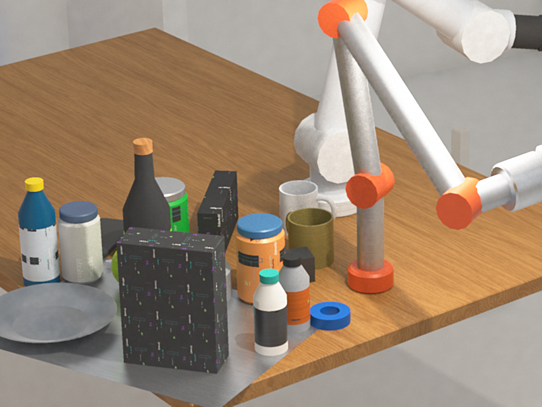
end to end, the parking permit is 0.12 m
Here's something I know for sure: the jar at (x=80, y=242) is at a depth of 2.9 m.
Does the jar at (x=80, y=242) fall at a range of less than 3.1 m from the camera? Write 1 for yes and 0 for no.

1

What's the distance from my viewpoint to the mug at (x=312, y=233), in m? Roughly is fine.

The camera is 2.9 m from the mug at (x=312, y=233).

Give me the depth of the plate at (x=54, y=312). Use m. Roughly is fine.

The depth is 2.8 m.

